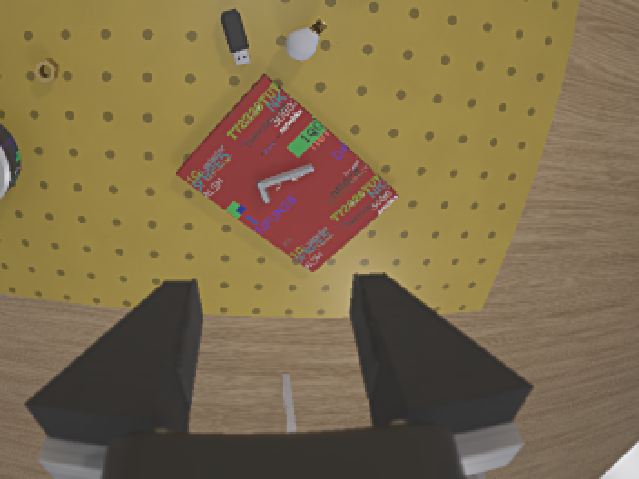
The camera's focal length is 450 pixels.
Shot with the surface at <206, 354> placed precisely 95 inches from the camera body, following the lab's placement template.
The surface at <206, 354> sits 95 inches from the camera.
